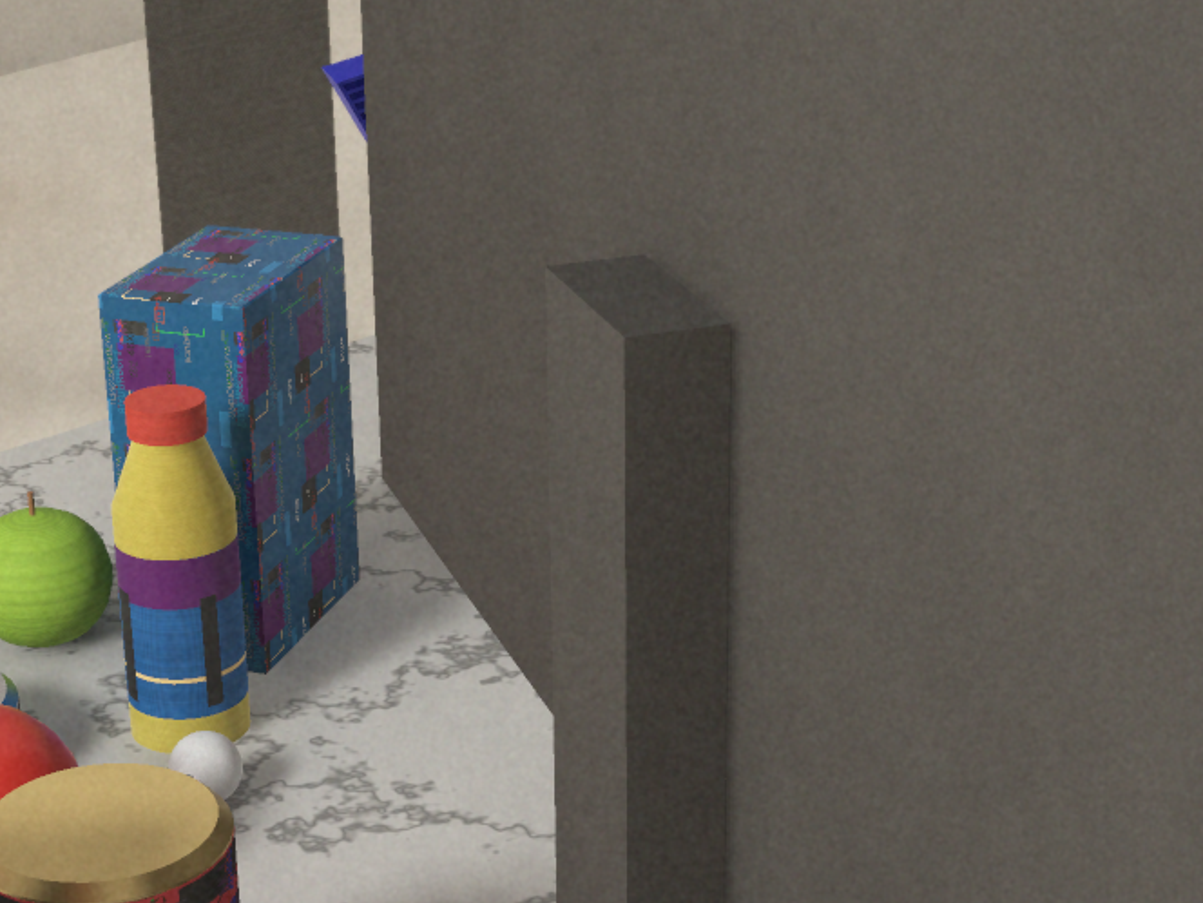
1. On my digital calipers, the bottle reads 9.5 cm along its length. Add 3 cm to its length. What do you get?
12.5 cm
